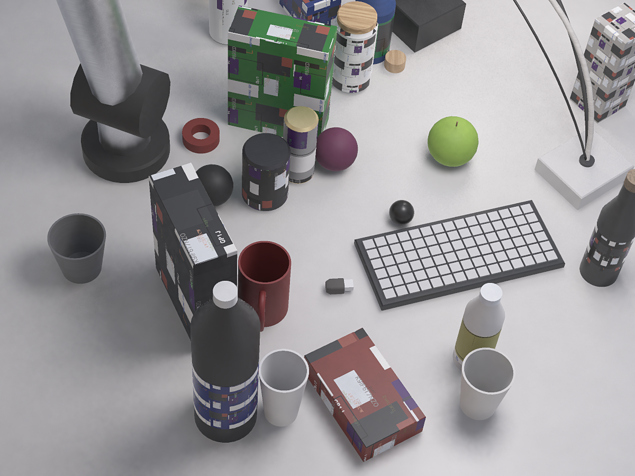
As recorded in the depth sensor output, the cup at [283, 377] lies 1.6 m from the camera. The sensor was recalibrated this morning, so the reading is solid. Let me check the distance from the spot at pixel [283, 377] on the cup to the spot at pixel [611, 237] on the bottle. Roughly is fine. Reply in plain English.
Measured point to point, the spot at pixel [283, 377] on the cup and the spot at pixel [611, 237] on the bottle are 0.5 m apart.
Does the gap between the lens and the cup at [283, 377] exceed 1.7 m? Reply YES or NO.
NO
